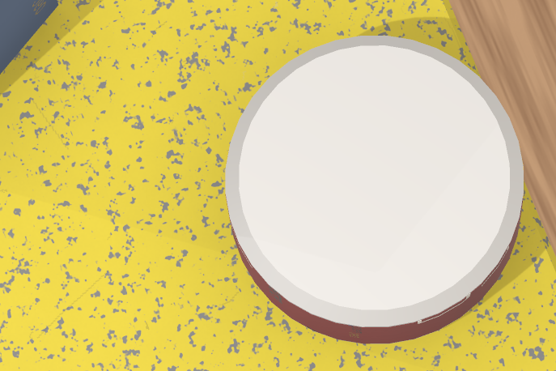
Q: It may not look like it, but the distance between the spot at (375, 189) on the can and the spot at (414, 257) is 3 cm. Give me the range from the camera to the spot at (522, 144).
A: 266.8 cm
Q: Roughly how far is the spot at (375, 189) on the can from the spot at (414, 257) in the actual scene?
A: 3 cm
